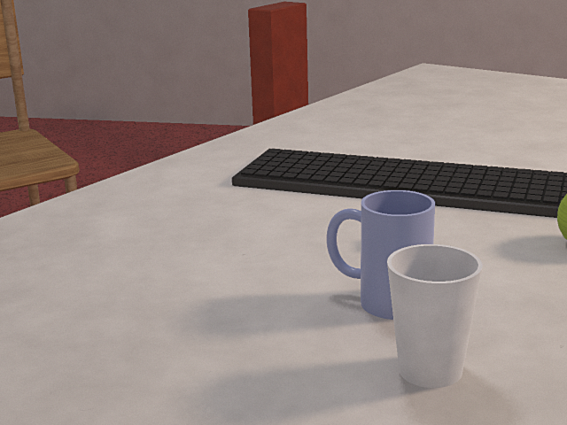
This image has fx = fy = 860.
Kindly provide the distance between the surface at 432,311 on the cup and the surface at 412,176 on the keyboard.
46.8 cm
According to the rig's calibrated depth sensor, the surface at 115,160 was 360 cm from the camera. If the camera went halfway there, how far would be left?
180 cm
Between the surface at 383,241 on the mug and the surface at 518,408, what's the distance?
18.4 cm
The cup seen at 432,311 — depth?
63 cm
